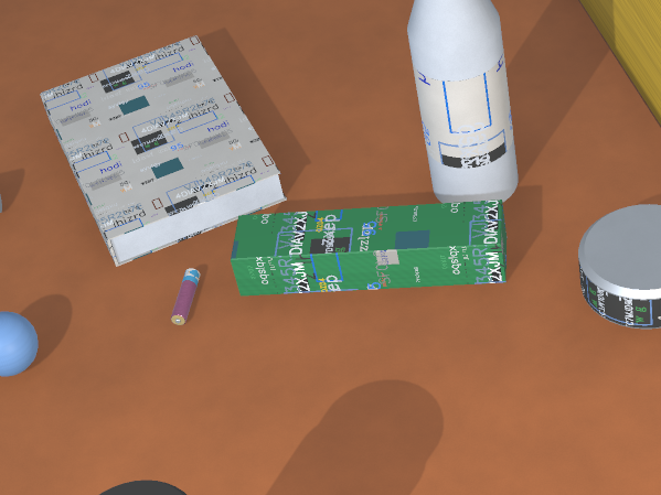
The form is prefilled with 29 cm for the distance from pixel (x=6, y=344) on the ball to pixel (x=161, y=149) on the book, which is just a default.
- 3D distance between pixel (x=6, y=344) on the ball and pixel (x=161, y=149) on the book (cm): 20.8
